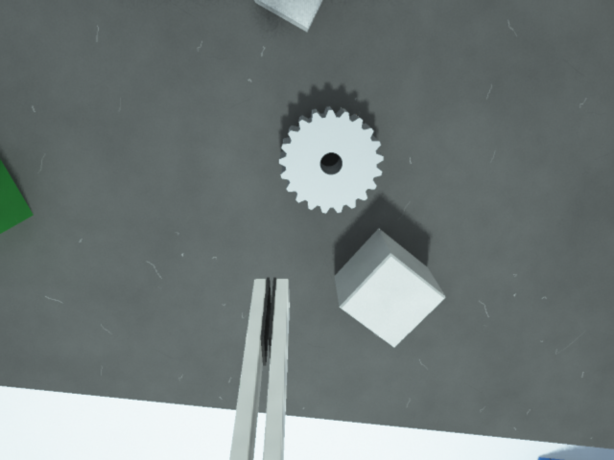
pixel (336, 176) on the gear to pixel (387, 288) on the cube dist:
0.068 metres
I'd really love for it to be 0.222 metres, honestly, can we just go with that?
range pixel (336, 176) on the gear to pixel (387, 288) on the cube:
0.068 metres
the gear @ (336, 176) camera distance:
0.254 metres
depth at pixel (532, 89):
0.261 metres
